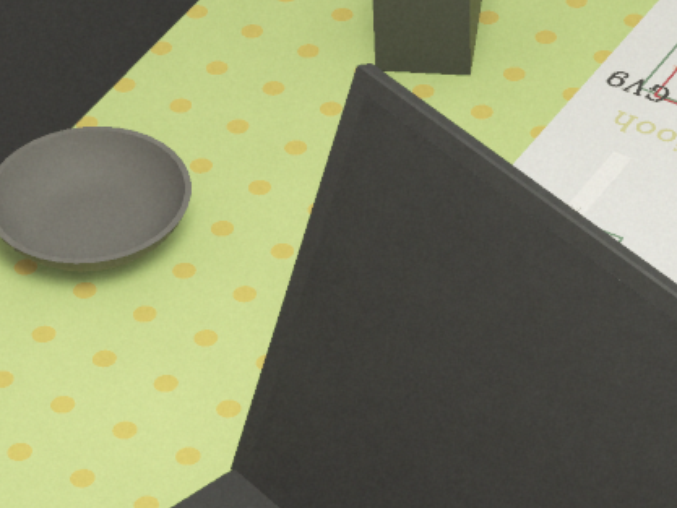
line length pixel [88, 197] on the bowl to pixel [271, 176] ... 0.09 meters.
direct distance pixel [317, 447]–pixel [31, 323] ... 0.18 meters.
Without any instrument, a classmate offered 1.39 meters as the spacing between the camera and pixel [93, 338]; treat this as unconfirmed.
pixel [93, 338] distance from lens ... 1.42 meters.
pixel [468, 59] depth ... 1.53 meters.
